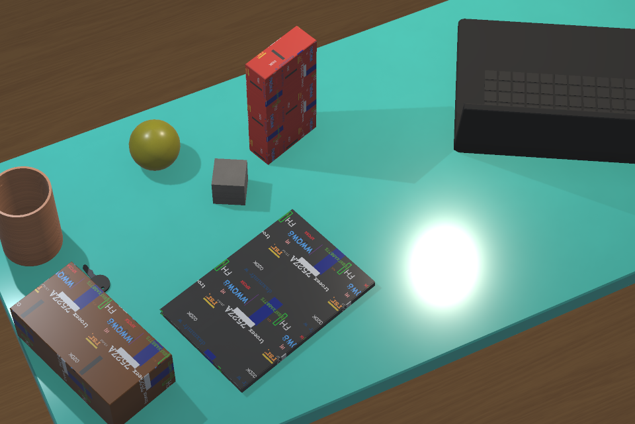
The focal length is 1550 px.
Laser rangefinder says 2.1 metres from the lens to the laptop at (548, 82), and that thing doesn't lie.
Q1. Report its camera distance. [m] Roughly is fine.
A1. 2.1 metres

